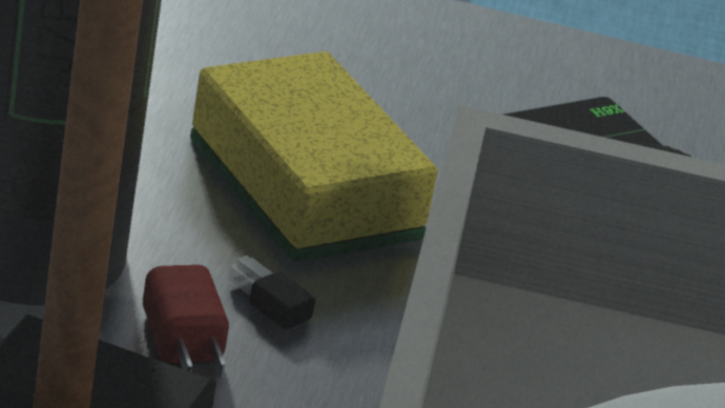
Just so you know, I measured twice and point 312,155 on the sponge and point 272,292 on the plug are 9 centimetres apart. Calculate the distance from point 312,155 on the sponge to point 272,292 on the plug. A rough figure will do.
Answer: 9 centimetres
